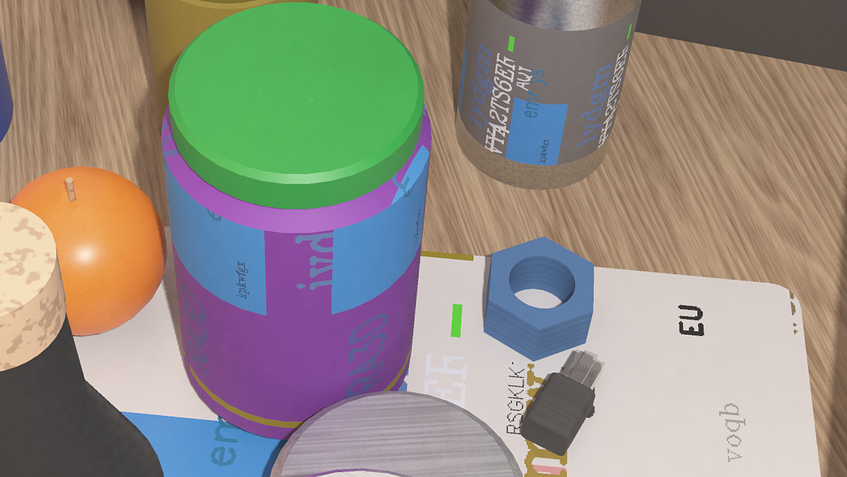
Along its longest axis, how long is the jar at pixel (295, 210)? 13.8 centimetres
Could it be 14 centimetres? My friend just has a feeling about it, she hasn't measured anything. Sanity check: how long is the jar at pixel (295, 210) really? 13.8 centimetres
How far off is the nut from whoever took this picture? 58 centimetres
